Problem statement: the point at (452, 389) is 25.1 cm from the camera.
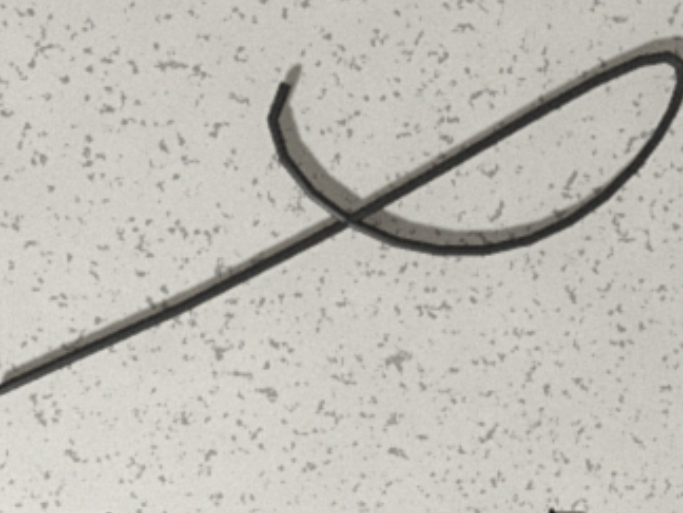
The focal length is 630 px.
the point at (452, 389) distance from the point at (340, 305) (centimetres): 5.8
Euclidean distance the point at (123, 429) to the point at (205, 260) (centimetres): 7.5
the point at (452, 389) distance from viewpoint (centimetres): 25.1
